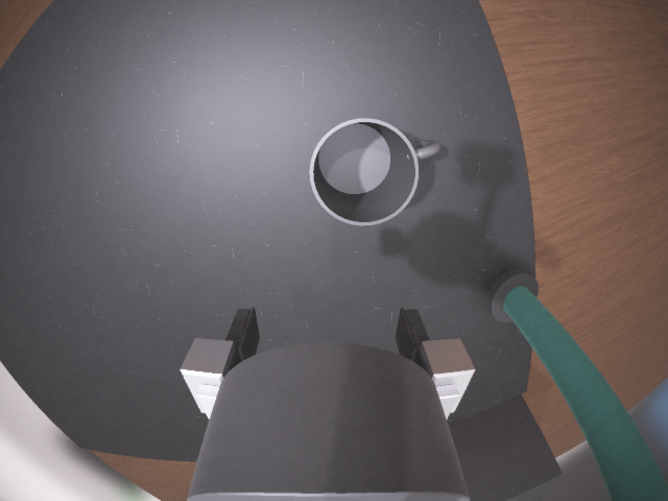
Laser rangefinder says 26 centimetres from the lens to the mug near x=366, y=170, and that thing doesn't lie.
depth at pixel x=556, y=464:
48.9 centimetres
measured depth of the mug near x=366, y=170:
26 centimetres
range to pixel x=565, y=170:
87.4 centimetres
